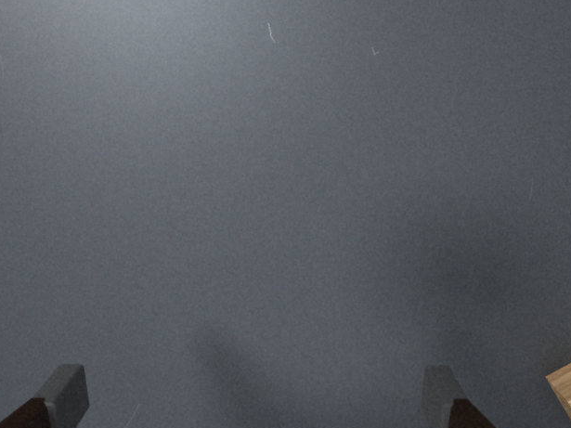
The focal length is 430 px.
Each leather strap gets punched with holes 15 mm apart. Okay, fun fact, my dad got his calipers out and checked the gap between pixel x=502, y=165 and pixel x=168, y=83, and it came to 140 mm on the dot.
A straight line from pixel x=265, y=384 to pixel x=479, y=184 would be 134 mm long.
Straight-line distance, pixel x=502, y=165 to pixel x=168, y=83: 140 mm.
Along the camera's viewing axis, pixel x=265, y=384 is 208 mm out.
